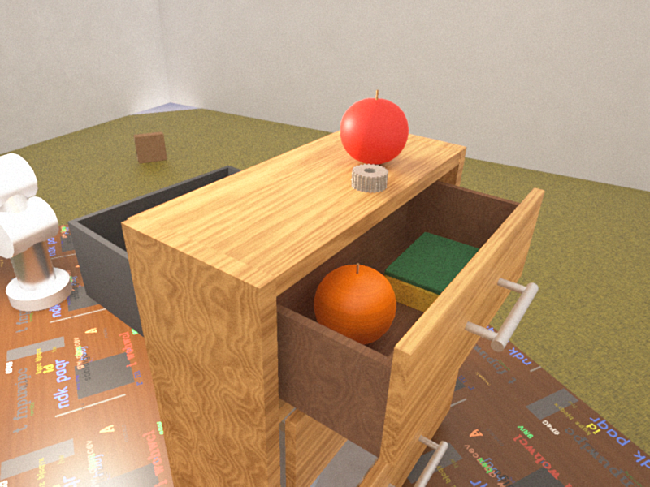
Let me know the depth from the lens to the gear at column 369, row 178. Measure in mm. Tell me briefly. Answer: Estimated at 472 millimeters.
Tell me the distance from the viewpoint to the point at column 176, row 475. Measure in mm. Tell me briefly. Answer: Depth: 567 millimeters.
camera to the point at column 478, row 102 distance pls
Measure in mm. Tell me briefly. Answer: Around 4026 millimeters.
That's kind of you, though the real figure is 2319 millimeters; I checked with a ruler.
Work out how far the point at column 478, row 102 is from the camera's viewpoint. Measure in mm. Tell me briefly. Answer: 2319 millimeters from the camera.
